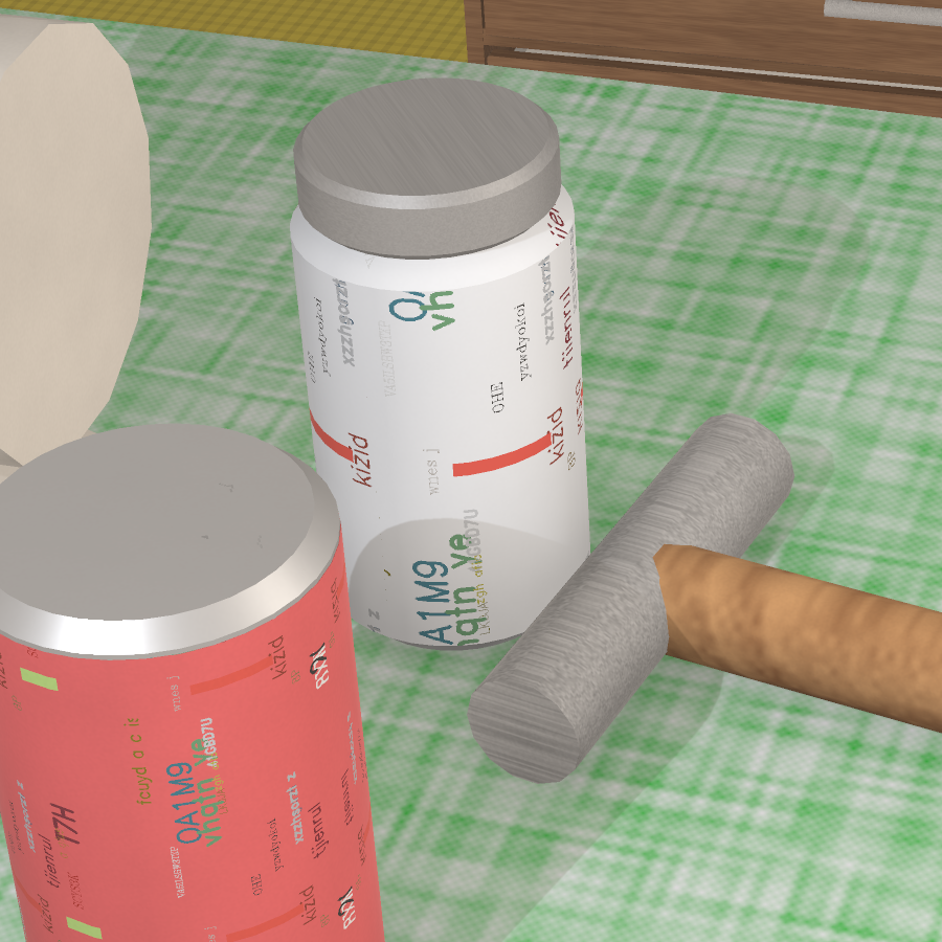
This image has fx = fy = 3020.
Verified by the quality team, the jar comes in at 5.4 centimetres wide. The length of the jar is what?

11.5 centimetres end to end.

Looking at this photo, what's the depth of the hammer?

That's 58.9 centimetres.

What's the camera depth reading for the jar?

That's 57.6 centimetres.

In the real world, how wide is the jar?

5.4 centimetres

